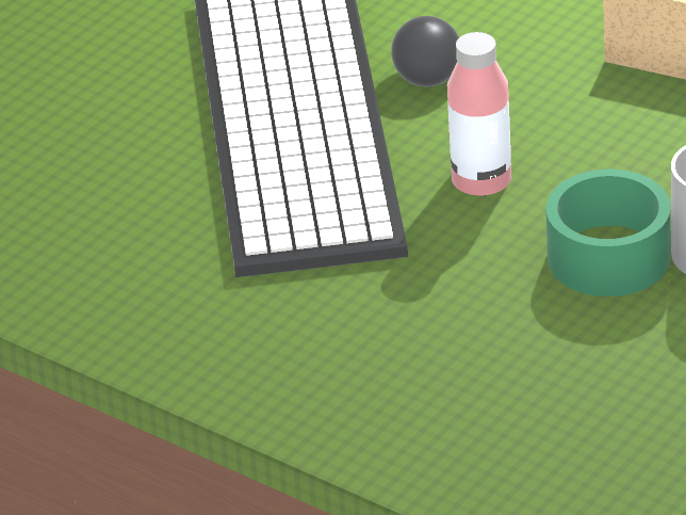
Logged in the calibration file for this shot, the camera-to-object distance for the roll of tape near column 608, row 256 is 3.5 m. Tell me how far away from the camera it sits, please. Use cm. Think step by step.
Distance ≈ 350.0 cm, as given
So the depth is 350.0 cm.
